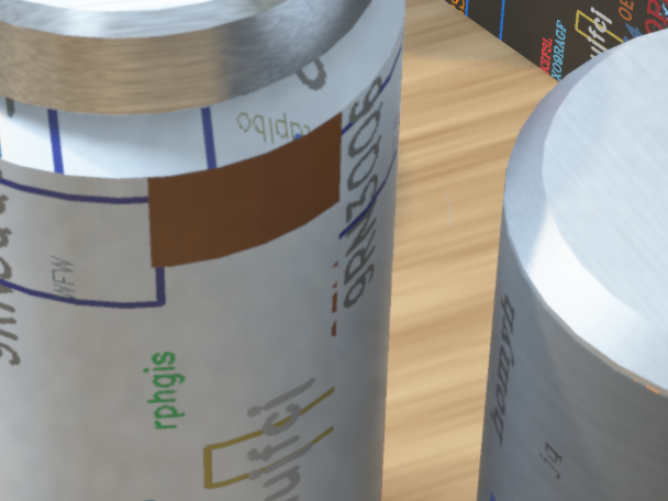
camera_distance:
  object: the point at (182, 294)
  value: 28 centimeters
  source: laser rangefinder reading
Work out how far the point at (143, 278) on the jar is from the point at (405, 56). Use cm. 18.1 centimeters
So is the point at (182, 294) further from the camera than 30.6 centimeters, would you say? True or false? False
